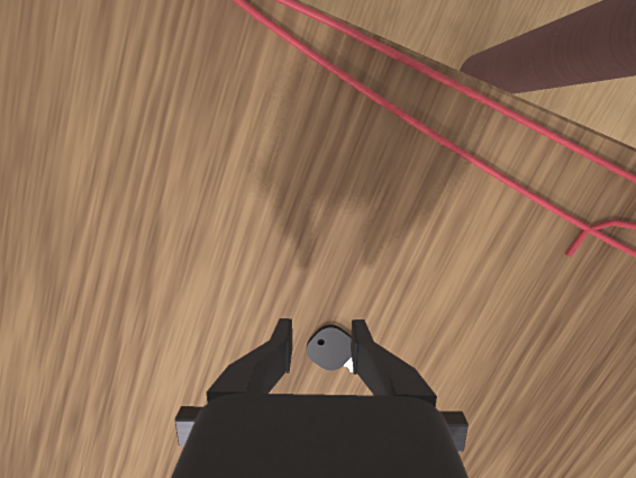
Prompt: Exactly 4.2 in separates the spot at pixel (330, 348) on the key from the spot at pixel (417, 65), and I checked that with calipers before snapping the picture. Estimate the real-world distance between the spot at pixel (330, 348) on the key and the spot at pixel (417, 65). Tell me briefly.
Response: 4.2 in, going by the figure you gave.

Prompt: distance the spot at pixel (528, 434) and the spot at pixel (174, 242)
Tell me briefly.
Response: 6.9 in

